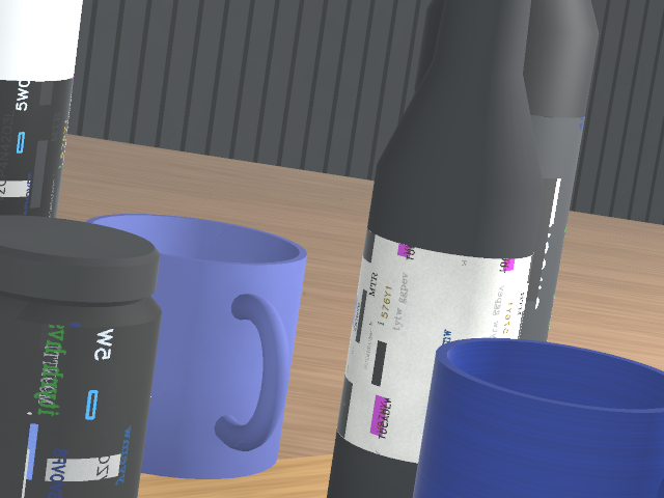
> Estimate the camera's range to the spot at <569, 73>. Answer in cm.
It's roughly 81.7 cm from the lens.
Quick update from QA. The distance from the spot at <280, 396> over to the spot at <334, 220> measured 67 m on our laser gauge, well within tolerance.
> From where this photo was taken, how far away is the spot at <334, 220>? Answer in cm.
About 138.4 cm from the camera.
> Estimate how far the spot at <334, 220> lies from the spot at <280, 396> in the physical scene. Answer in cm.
67 m can't be right. It looks like about 67.4 cm.
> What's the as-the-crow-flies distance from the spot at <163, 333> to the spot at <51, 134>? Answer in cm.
The distance is about 11.6 cm.
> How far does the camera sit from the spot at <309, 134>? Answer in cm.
Looks like 362.5 cm.
